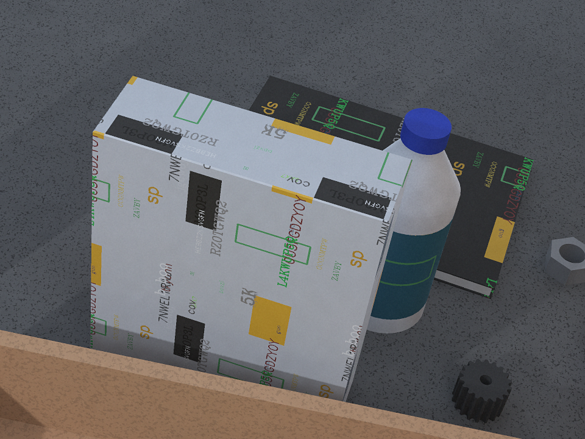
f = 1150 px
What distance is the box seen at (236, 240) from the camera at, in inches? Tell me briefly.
25.1in from the camera.
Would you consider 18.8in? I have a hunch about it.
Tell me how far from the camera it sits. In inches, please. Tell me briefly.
Depth: 25.1in.
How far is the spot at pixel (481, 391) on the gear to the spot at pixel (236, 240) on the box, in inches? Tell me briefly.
roughly 8.5in
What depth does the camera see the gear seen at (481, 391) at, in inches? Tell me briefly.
Roughly 29.5in from the viewpoint.
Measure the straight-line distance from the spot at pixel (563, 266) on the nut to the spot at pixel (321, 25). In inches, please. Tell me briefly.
Estimated: 13.7in.
